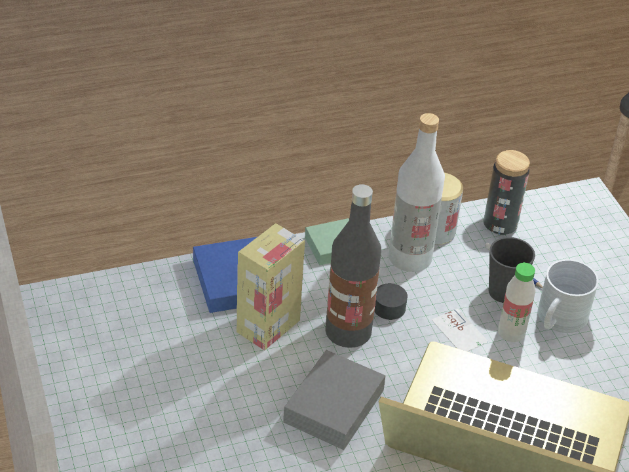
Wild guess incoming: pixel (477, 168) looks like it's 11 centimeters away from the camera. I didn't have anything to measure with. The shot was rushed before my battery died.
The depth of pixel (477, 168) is 380 centimeters.
